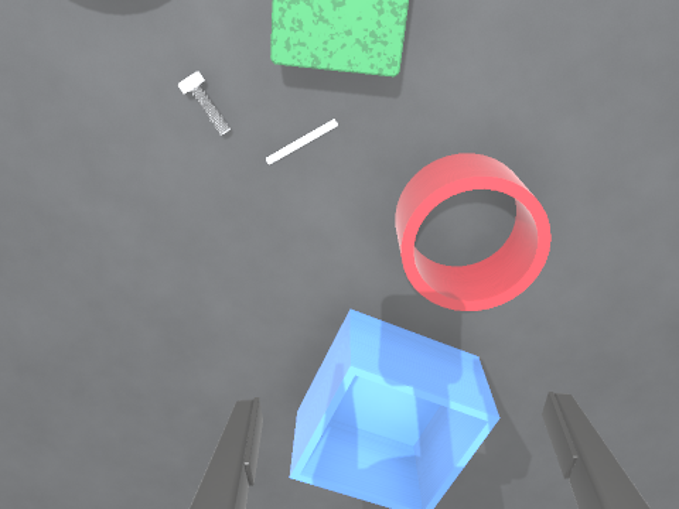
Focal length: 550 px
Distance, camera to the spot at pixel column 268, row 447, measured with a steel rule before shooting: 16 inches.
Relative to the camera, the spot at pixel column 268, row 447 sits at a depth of 16 inches.
